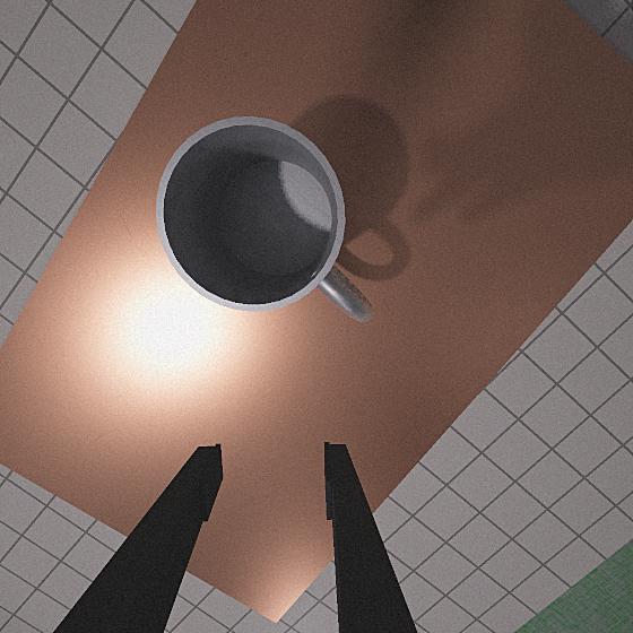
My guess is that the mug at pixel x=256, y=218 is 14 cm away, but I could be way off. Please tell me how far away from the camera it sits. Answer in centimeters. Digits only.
25.5
